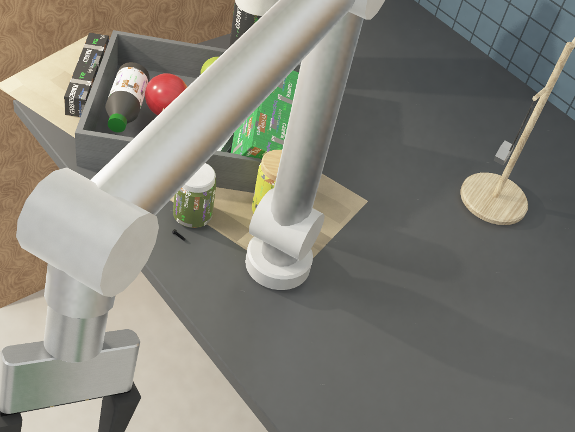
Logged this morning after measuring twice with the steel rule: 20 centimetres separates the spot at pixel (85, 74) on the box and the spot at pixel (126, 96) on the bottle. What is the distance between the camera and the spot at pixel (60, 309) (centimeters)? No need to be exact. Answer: 85
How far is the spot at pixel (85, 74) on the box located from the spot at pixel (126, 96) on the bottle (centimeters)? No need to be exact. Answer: 20
